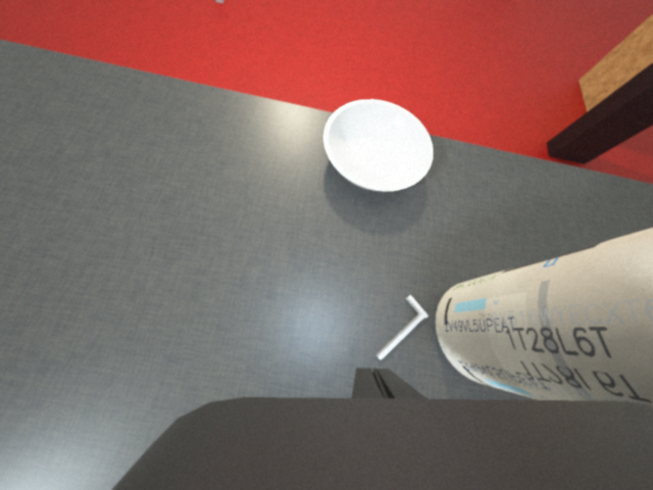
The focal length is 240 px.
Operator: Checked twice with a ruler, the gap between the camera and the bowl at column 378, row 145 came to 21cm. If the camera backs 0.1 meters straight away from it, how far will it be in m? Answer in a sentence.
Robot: It works out to 0.31 meters.
